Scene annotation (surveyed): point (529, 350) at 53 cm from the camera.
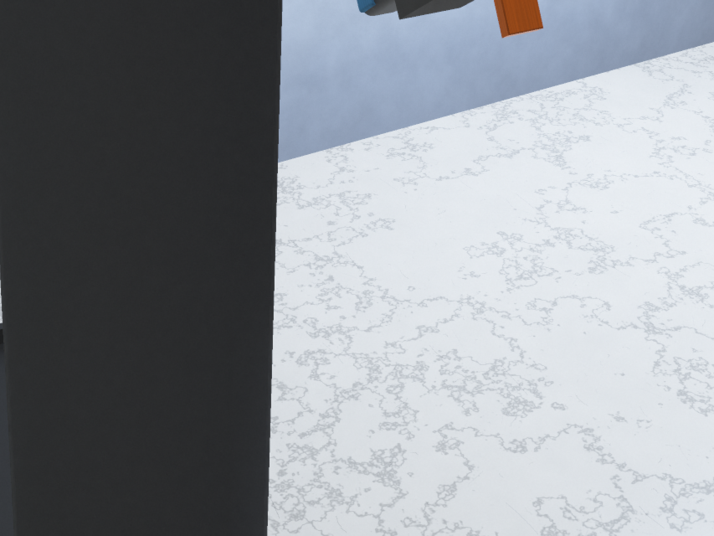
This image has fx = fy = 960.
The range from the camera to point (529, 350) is 53 cm.
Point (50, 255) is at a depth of 14 cm.
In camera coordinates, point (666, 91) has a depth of 87 cm.
